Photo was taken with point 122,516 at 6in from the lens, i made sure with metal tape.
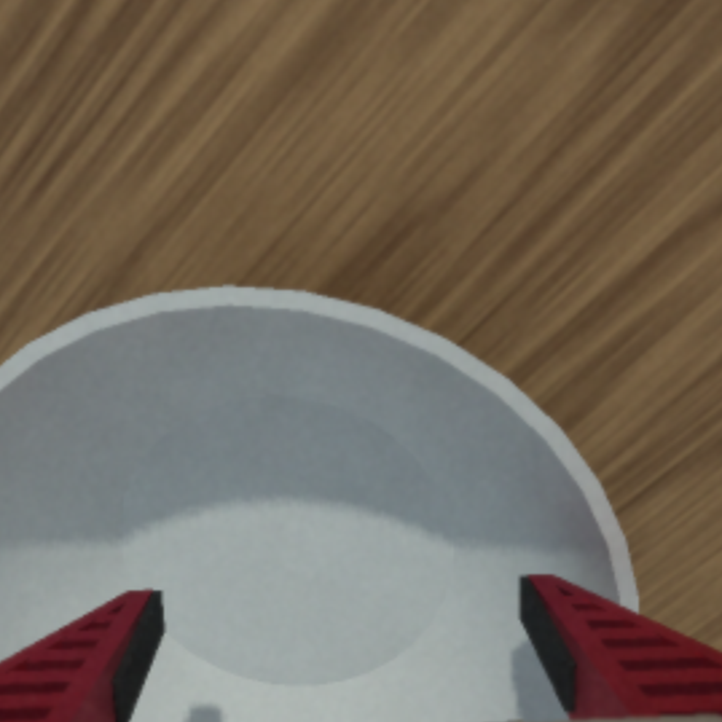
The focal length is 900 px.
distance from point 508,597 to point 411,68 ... 3in
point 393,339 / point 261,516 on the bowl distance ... 2in
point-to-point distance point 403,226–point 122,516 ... 3in
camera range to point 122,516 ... 6in
